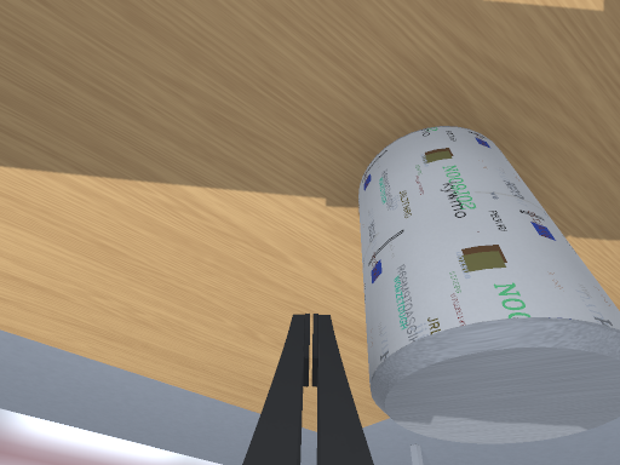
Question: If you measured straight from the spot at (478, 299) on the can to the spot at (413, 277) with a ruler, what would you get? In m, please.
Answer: around 0.02 m

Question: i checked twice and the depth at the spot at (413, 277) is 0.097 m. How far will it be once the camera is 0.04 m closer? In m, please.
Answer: 0.057 m

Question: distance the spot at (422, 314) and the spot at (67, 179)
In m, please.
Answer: around 0.206 m

